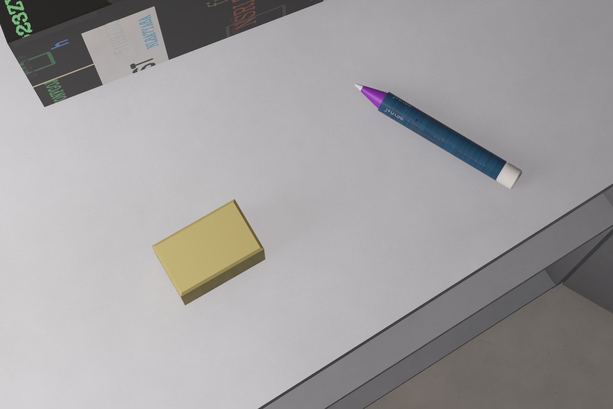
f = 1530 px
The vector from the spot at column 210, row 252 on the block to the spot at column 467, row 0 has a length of 18.7 centimeters.
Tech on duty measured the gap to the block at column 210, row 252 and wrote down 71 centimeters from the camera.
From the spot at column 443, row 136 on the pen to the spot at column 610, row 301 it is 55.8 centimeters.
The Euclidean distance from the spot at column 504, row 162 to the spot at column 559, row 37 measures 7.4 centimeters.
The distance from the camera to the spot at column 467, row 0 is 76.8 centimeters.
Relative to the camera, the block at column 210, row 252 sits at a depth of 71 centimeters.
